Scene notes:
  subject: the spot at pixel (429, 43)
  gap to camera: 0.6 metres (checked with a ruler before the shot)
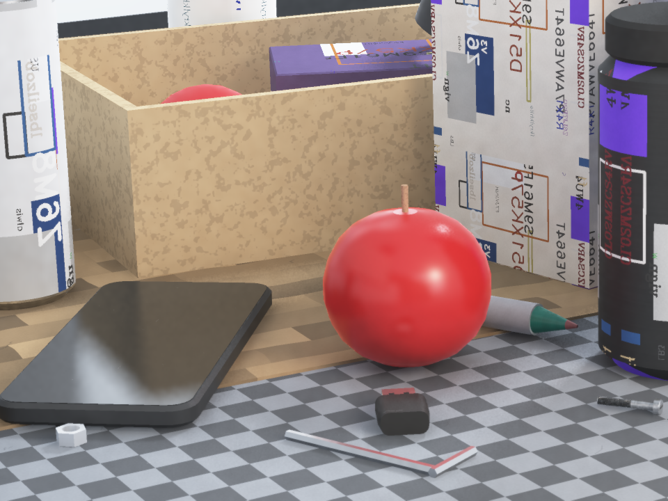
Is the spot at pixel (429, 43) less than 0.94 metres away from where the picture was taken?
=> Yep
